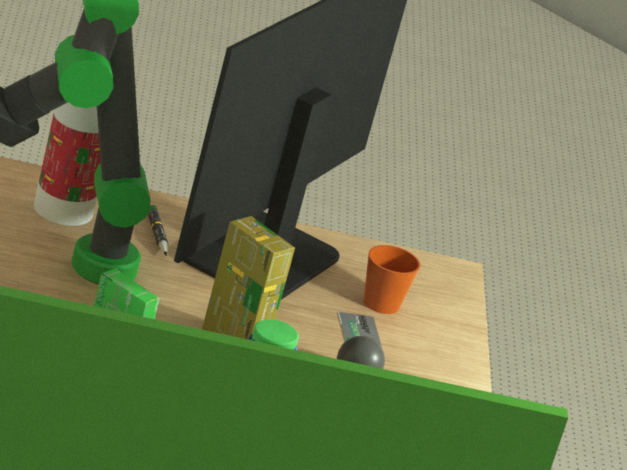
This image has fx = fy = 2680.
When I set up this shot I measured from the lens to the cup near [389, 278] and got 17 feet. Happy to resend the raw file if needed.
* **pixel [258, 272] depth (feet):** 16
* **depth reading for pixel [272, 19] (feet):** 29
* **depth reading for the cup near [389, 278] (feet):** 17
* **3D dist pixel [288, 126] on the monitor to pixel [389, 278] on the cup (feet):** 1
